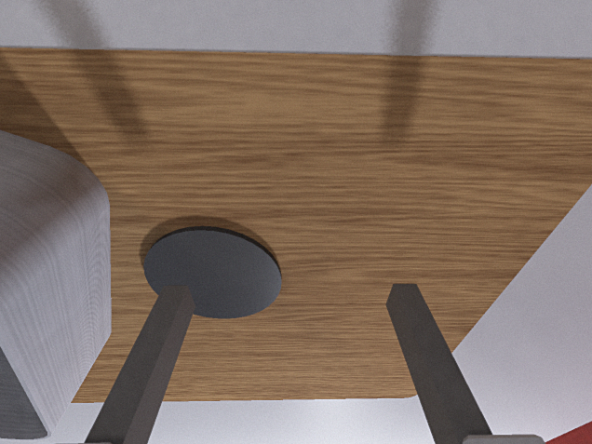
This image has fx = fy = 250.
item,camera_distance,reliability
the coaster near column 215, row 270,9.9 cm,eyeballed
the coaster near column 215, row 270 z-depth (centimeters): 16.4
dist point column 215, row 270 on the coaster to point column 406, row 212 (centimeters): 12.2
